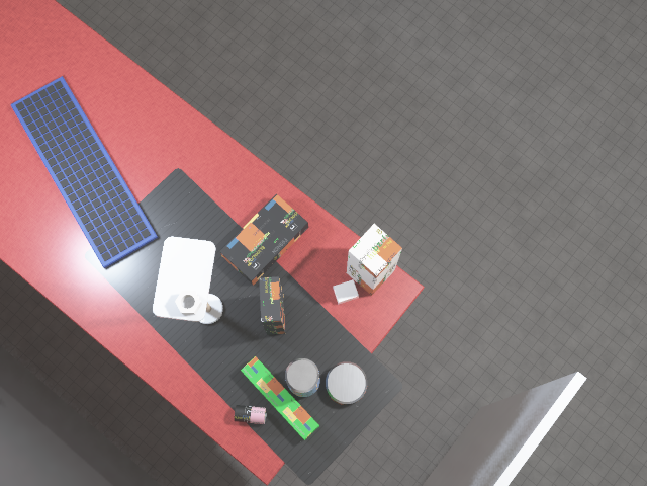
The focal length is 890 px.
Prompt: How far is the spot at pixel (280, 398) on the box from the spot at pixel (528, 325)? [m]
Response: 1.21 m

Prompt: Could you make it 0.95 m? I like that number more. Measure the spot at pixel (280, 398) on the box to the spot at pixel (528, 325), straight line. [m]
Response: 1.21 m

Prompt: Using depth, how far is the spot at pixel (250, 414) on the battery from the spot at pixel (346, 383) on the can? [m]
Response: 0.2 m

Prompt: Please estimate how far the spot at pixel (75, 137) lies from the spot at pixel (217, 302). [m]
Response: 0.48 m

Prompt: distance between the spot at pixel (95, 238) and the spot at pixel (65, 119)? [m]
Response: 0.28 m

